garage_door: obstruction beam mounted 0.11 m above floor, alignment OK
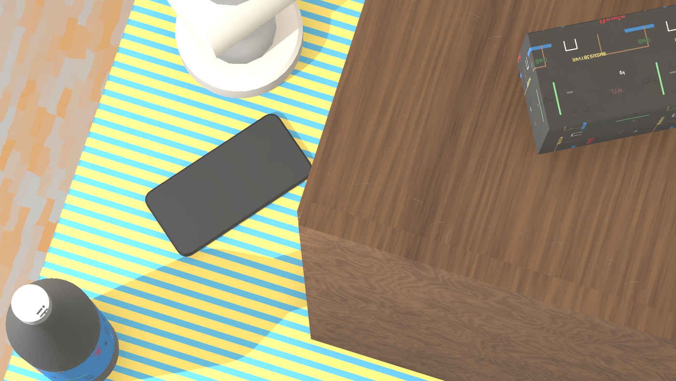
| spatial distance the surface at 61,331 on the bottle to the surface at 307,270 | 0.28 m |
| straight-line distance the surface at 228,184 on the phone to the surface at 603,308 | 0.67 m |
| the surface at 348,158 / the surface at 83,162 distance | 0.65 m |
